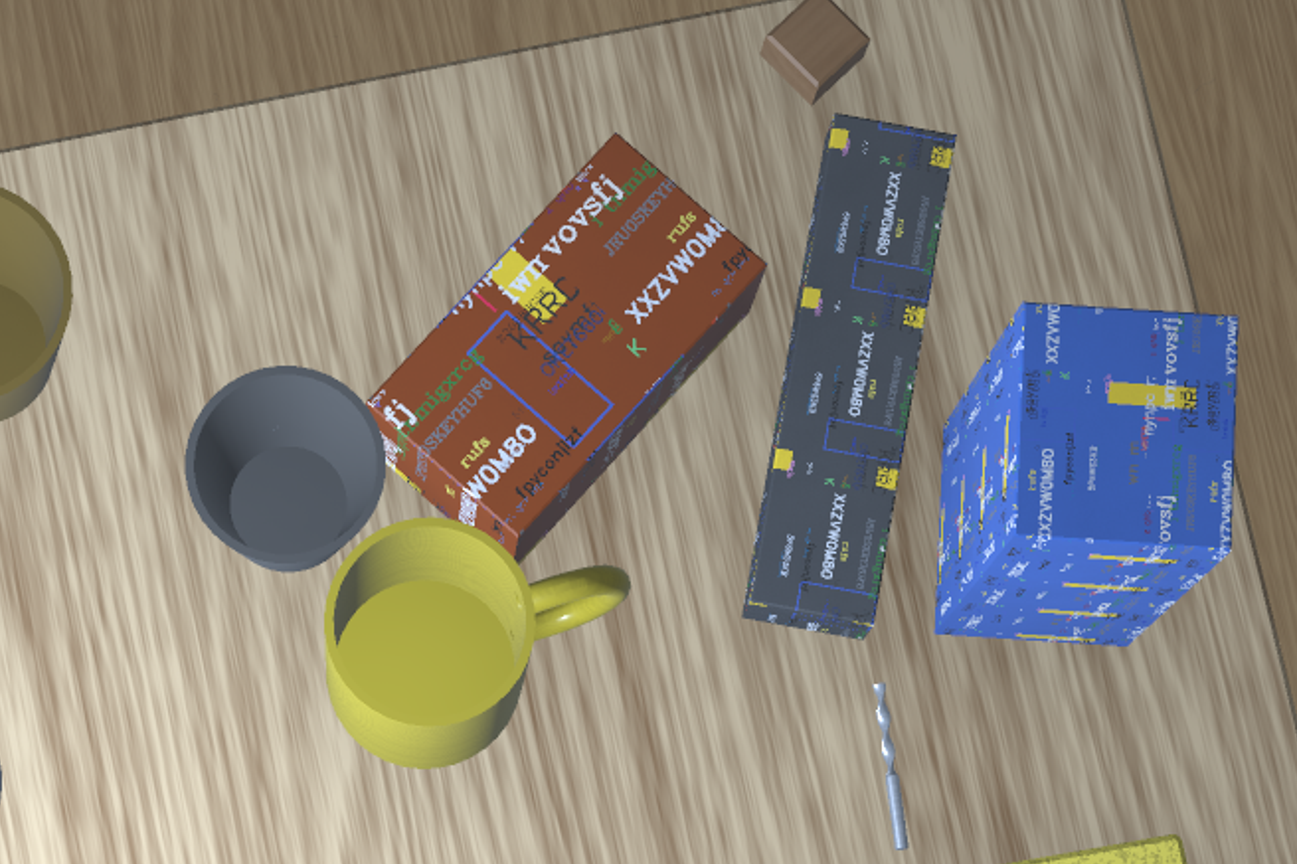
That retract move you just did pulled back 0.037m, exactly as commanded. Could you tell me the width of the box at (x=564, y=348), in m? 0.07
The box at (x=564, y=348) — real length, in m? 0.13
